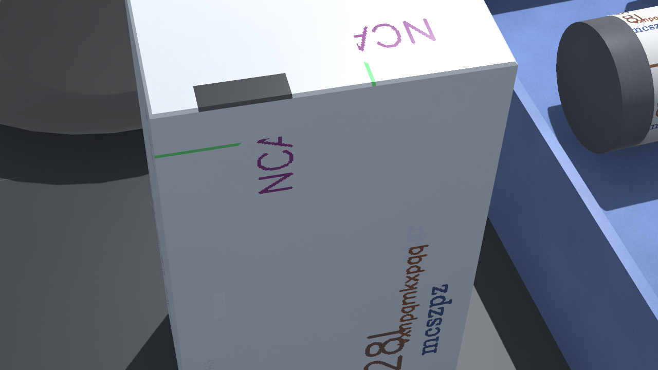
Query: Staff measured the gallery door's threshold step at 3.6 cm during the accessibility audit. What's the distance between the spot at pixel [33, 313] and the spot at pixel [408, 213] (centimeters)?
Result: 19
